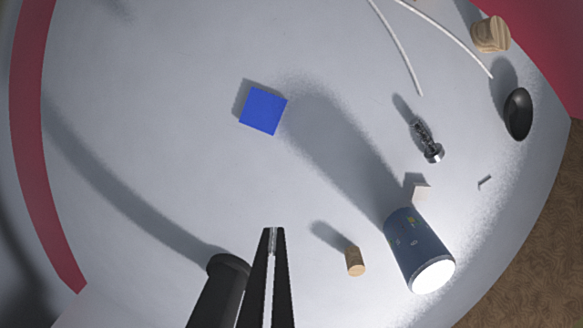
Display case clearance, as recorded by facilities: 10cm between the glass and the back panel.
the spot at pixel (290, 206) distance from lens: 30cm.
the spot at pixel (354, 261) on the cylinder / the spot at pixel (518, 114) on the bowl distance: 40cm.
